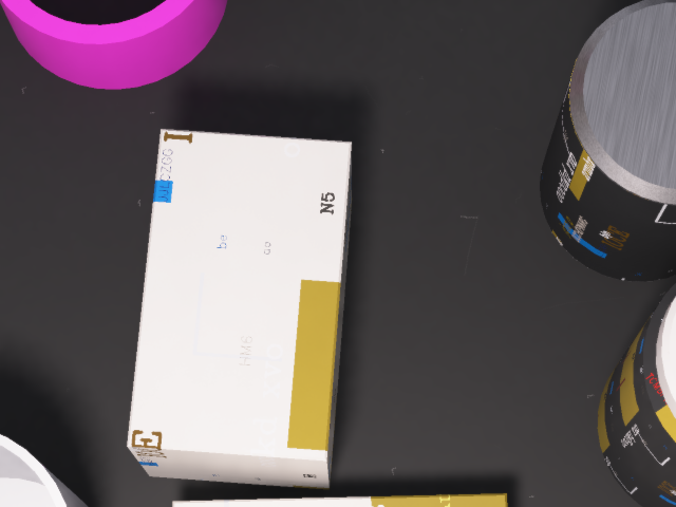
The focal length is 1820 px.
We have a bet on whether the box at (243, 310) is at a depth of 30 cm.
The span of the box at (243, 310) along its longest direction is 12.9 cm.
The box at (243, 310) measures 6.9 cm across.
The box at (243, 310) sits 62.2 cm from the camera.
